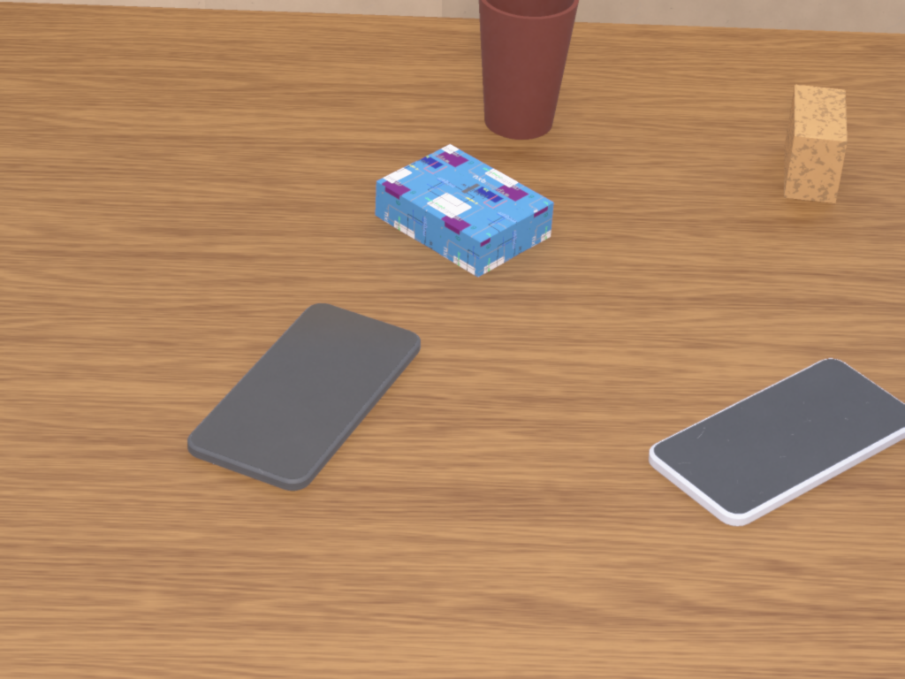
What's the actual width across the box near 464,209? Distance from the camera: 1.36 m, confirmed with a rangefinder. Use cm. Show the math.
Distance ≈ 136.0 cm (as stated)
Endpoints: (396, 171), (529, 247)
Size in the image = √((529 − 396)² + (247 − 171)²) = 153 px
Focal length ≈ 2150 px
Real size = distance × size in the image ÷ focal length = 136.0 × 153 ÷ 2150 = 9.7 cm
